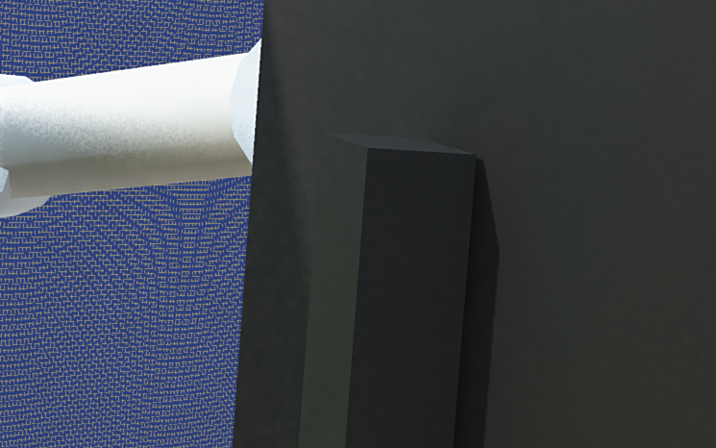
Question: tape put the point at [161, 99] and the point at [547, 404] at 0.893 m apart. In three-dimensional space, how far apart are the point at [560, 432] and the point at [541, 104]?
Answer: 0.089 m

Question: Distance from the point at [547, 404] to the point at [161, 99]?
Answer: 0.893 m

